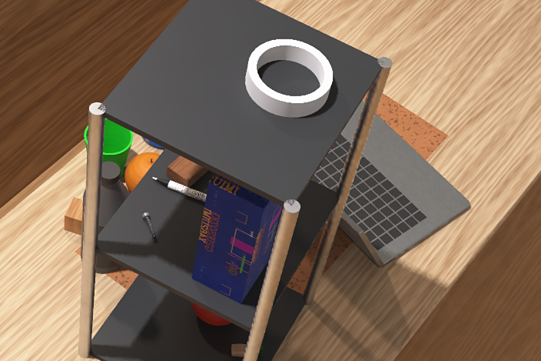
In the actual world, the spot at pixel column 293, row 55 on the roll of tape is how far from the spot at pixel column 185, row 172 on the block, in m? 0.27
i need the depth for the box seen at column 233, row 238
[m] 1.37
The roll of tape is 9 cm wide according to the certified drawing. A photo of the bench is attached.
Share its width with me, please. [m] 0.09
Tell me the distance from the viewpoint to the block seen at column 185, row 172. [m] 1.5
